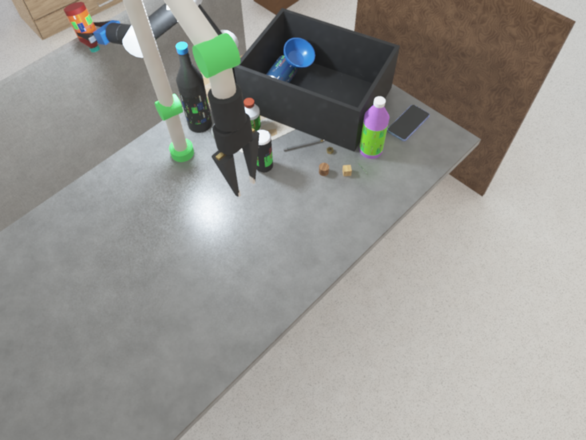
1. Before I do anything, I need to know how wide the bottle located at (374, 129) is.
~0.06m
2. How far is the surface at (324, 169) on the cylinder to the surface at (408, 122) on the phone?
~0.33m
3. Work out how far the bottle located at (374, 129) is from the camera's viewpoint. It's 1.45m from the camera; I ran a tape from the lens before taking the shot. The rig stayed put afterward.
1.45m
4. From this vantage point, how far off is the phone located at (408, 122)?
~1.62m
